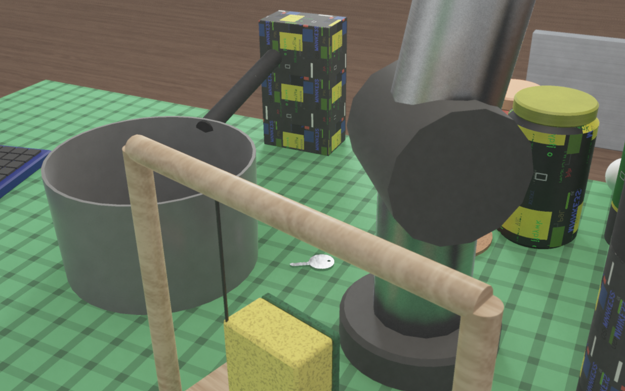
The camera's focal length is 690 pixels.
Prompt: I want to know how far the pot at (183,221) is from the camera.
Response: approx. 0.593 meters

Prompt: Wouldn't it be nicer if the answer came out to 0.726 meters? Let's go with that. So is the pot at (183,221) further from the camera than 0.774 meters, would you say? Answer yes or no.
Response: no

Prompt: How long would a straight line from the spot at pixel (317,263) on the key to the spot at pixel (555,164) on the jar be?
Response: approx. 0.251 meters

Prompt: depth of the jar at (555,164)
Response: approx. 0.669 meters

